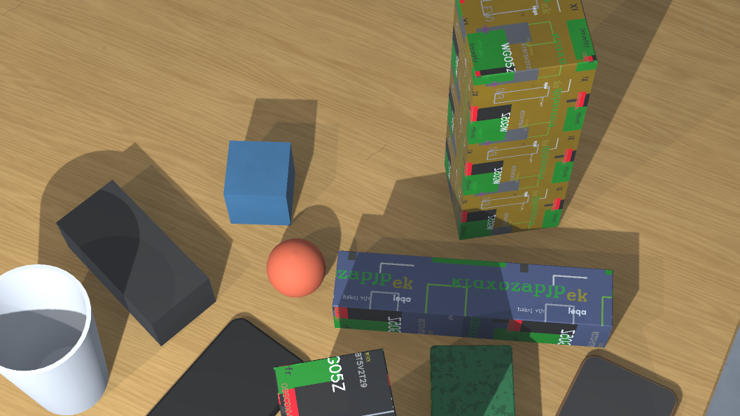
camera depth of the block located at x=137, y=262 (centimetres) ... 90.5
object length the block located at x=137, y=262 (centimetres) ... 11.7
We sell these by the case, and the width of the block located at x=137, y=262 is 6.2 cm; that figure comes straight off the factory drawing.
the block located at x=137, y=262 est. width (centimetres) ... 6.2
